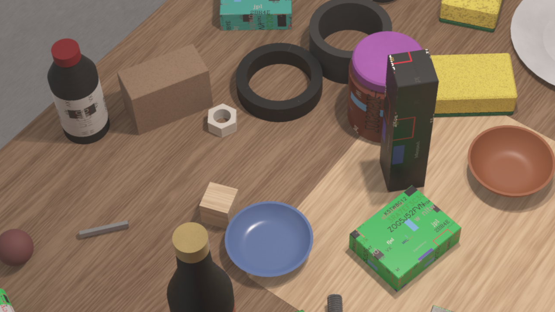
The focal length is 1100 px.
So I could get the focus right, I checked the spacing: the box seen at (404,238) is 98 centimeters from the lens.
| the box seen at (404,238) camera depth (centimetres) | 98 |
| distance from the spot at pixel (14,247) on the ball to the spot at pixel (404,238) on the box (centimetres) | 34.7 |
